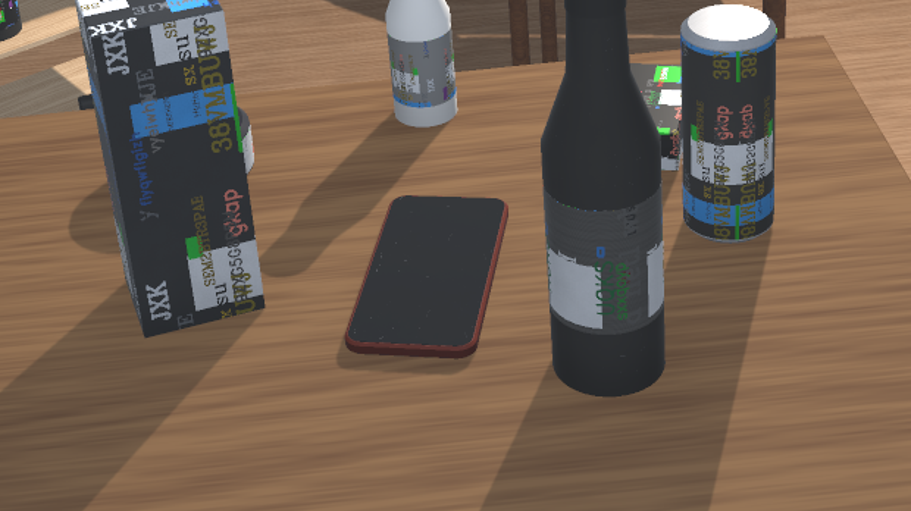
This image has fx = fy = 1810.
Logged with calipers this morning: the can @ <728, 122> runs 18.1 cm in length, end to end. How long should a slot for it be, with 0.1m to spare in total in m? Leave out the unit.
0.281

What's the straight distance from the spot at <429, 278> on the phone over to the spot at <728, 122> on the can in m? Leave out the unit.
0.247

